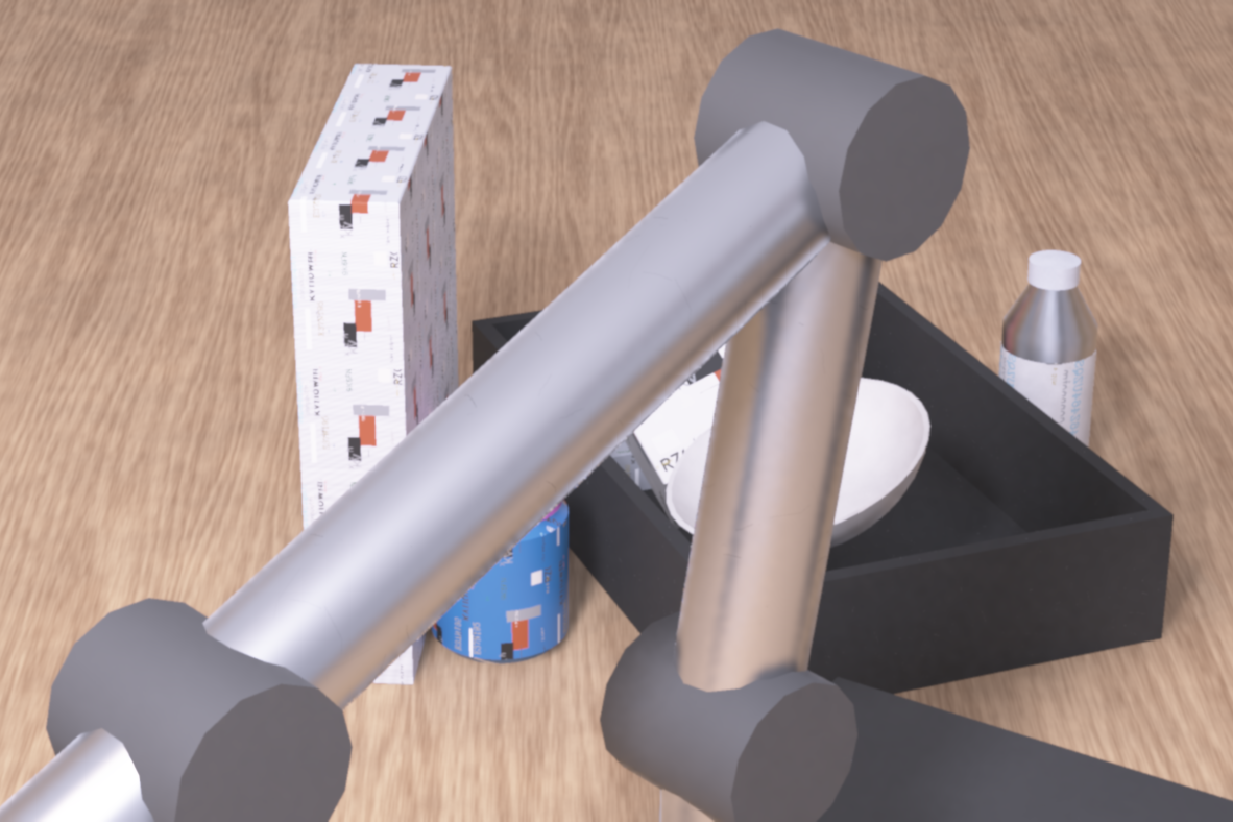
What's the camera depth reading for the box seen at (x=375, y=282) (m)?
1.41
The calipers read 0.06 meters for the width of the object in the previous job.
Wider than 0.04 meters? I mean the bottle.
yes
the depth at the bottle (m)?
1.68
